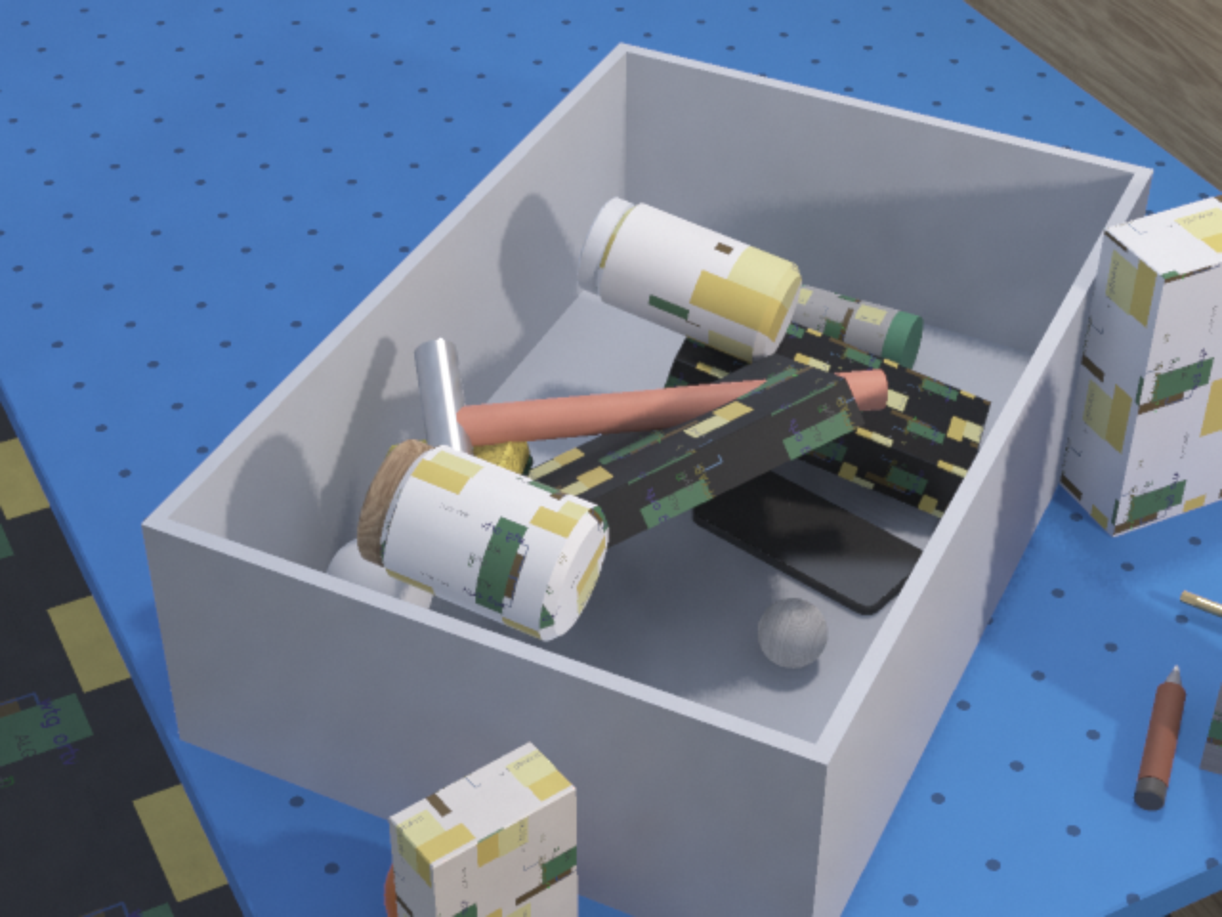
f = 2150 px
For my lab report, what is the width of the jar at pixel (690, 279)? Roughly 0.07 m
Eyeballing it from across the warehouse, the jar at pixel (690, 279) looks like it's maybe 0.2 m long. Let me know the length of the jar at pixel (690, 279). Roughly 0.14 m
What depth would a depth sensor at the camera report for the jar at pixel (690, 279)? Roughly 1.39 m
